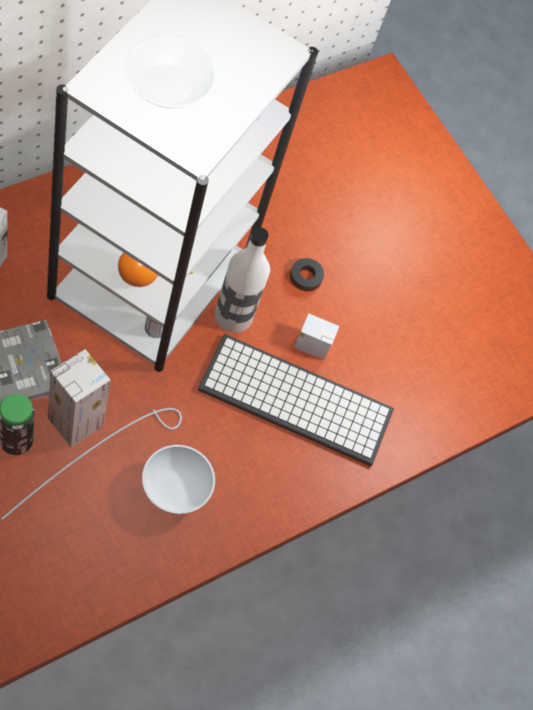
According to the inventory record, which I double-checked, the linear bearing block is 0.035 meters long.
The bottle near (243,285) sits 2.26 meters from the camera.
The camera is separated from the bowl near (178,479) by 2.26 meters.
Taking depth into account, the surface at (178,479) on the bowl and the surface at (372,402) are 0.41 meters apart.
